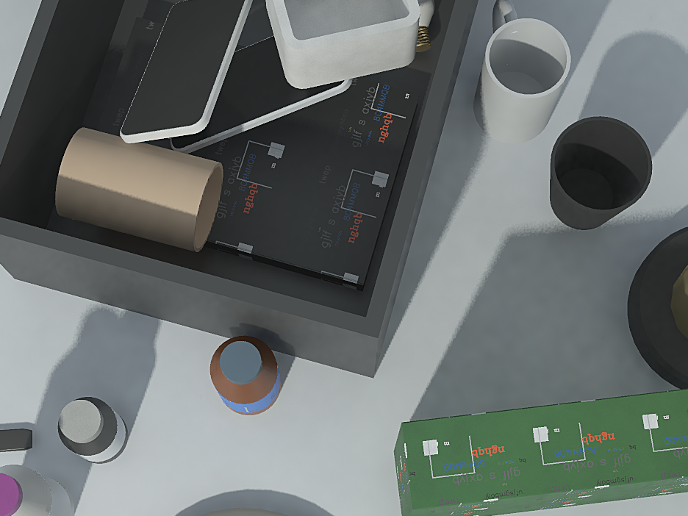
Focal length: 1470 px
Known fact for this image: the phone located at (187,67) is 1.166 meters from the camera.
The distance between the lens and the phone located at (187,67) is 1.166 meters.
